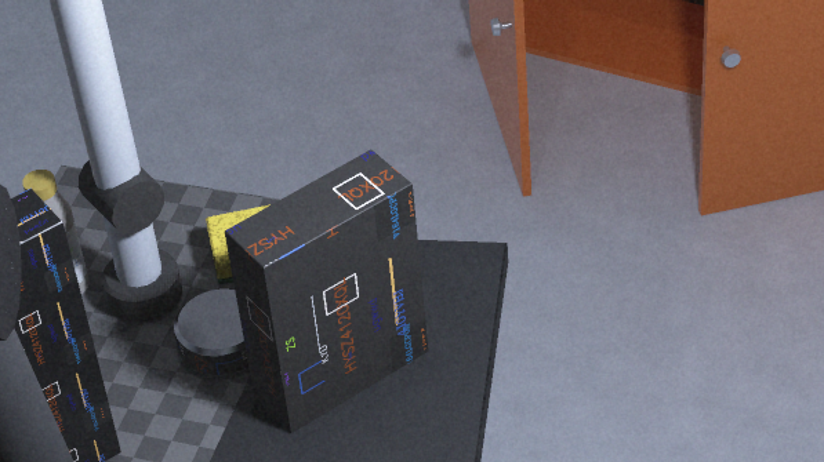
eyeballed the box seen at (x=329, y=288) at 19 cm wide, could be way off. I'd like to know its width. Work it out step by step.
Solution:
Depth ≈ 191.5 cm
Edges: (245, 338), (417, 242)
Size in the image = √((417 − 245)² + (338 − 242)²) = 197 px
Focal length ≈ 2200 px
True size = depth × size in the image ÷ focal length = 191.5 × 197 ÷ 2200 = 17.1 cm
